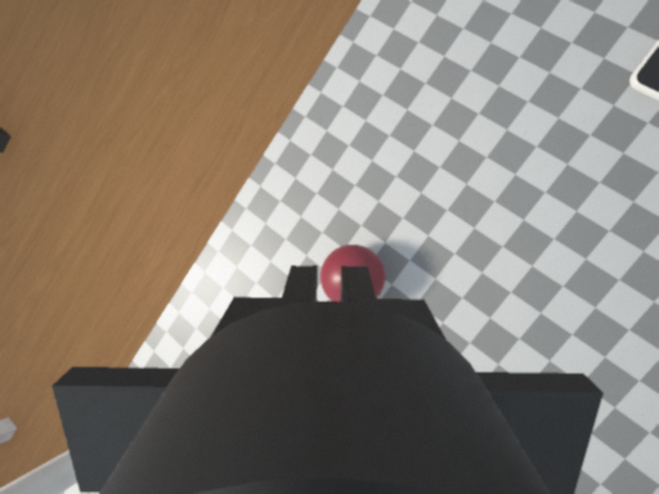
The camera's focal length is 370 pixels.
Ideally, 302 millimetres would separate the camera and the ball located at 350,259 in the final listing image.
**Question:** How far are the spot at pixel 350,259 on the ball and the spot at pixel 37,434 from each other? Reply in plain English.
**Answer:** The 3D distance between the spot at pixel 350,259 on the ball and the spot at pixel 37,434 comes to 2152 millimetres.

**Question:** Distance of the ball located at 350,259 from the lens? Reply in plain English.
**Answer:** Relative to the camera, the ball located at 350,259 sits at a depth of 348 millimetres.

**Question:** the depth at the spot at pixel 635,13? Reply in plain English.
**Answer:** Seen from the camera, the spot at pixel 635,13 lies at a depth of 339 millimetres.

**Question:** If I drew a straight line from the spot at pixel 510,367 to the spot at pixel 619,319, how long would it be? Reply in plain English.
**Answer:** The segment joining the spot at pixel 510,367 and the spot at pixel 619,319 has a length of 106 millimetres.

